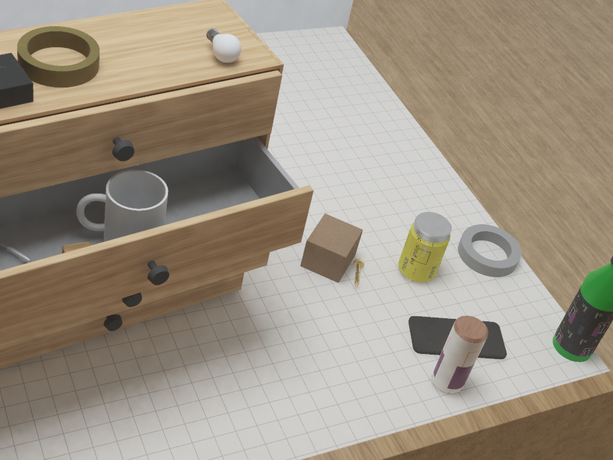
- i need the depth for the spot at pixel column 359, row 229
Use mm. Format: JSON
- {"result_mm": 1633}
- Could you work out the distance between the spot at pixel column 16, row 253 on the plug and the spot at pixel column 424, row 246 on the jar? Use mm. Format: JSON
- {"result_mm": 684}
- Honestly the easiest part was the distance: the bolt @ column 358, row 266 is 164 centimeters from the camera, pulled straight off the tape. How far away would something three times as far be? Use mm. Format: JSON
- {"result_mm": 4920}
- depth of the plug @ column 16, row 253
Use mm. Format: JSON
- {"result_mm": 1222}
